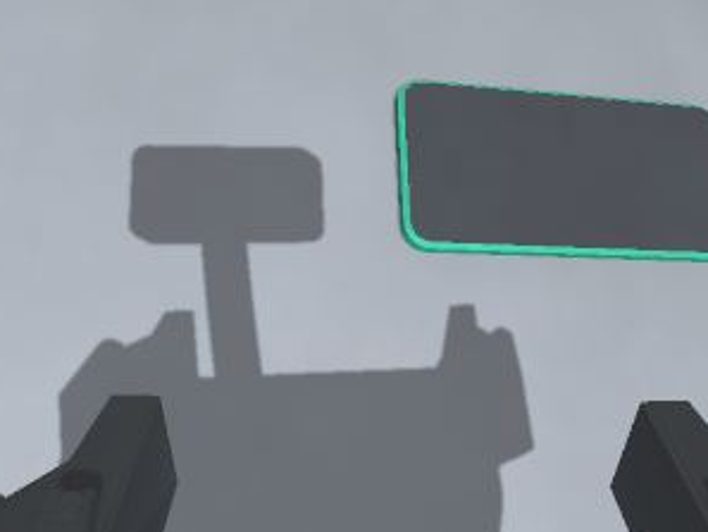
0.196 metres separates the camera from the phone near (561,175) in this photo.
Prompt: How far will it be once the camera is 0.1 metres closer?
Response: That comes to 0.096 metres.

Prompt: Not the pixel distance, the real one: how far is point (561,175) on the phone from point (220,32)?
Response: The straight-line distance between point (561,175) on the phone and point (220,32) is 0.116 metres.

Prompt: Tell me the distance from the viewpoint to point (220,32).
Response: Point (220,32) has a depth from the camera of 0.192 metres.

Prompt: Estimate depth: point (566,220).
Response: The range from the camera to point (566,220) is 0.192 metres.

